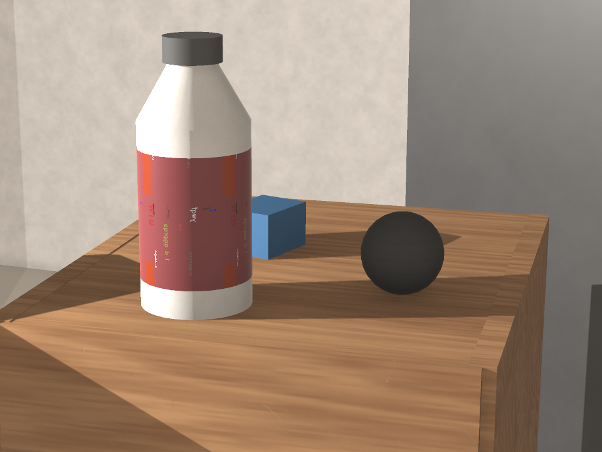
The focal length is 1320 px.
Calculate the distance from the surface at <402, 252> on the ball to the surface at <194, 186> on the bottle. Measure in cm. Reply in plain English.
That's roughly 11.3 cm.
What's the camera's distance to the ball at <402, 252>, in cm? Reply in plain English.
About 67.6 cm from the camera.
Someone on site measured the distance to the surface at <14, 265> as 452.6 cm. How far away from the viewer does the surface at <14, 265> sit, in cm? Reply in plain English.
I'll go with the given 452.6 cm.
